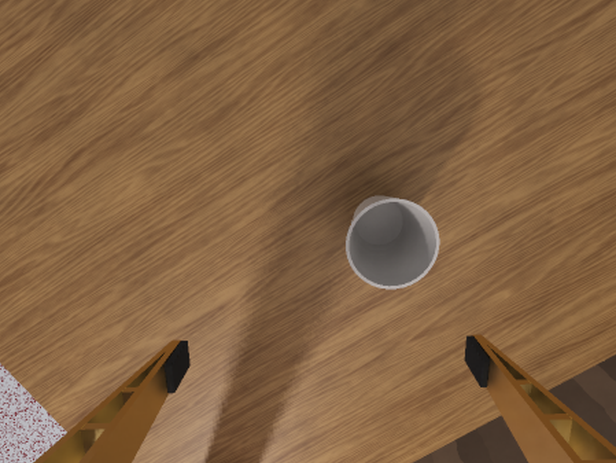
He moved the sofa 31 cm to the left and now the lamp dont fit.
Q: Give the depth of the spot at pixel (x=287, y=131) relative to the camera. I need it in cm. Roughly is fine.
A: Somewhere near 43 cm.
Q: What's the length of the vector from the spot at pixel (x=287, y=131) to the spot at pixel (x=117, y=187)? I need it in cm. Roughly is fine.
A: I'd say 20 cm.
